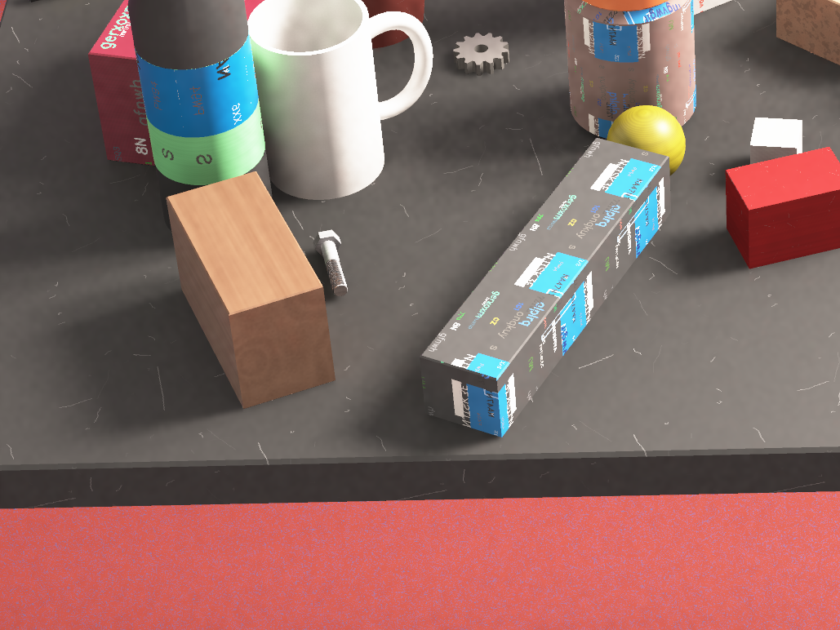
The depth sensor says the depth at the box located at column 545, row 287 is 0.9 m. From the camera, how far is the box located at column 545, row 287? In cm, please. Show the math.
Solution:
Distance = 90.0 cm (given)
There's nothing to calculate: the depth is 90.0 cm.
